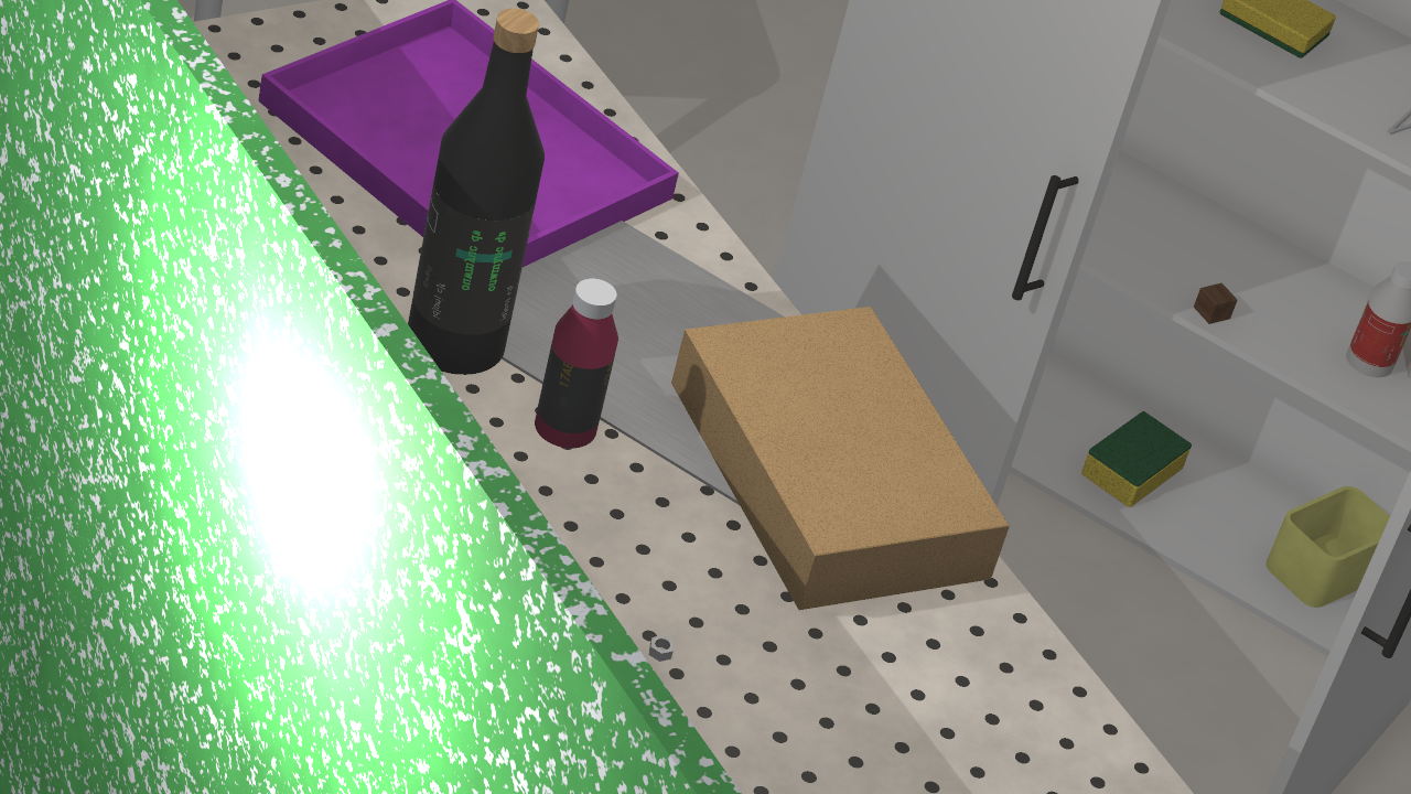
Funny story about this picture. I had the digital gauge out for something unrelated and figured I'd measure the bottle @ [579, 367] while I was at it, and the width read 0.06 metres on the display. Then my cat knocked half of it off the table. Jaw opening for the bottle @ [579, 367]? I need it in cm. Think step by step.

True size = 6.0 cm (given)
No estimate is needed, so the answer is 6.0 cm.
